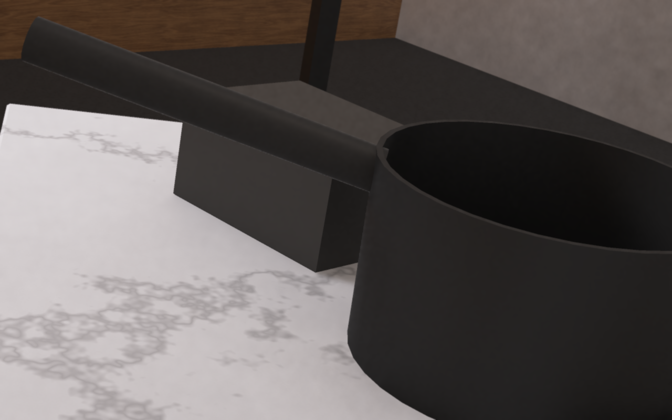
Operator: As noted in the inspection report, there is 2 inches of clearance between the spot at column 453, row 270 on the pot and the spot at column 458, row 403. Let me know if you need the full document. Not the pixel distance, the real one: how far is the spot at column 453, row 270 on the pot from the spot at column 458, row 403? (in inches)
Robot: 2
